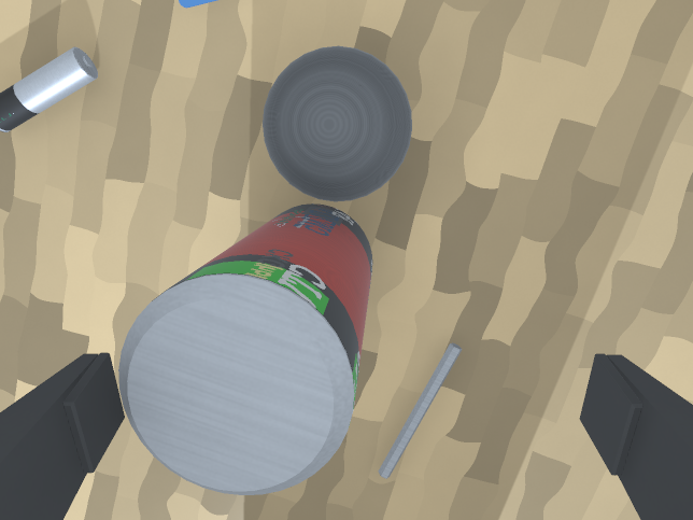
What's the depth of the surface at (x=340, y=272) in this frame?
approximately 0.146 m
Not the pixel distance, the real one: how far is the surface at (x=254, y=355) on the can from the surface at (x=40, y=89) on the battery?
approximately 0.182 m
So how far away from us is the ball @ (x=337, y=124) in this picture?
approximately 0.171 m
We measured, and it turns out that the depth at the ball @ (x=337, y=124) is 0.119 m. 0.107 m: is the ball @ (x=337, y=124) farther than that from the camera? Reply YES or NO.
YES
